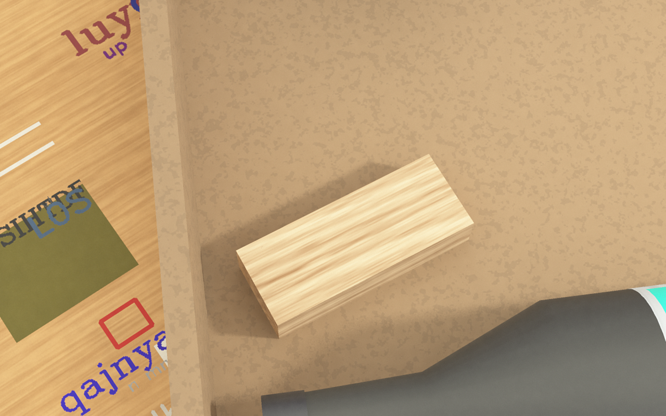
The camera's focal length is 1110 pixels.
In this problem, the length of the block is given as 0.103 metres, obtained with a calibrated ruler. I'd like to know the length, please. 0.103 metres.
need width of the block 0.044 metres.
